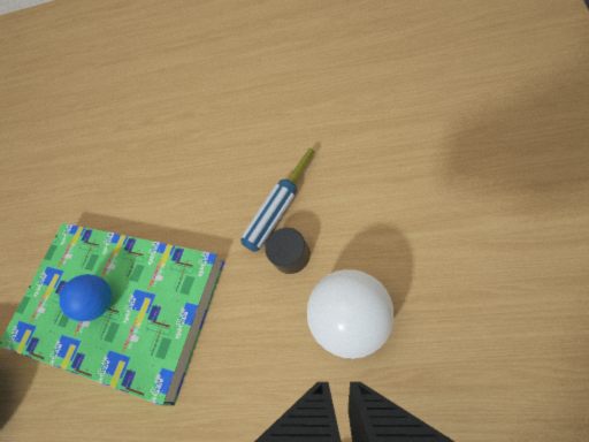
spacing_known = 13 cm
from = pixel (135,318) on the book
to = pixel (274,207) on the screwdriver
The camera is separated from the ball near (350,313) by 21 cm.
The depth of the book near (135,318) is 28 cm.
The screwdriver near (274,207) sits 29 cm from the camera.
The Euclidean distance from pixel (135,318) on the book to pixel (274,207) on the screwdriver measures 13 cm.
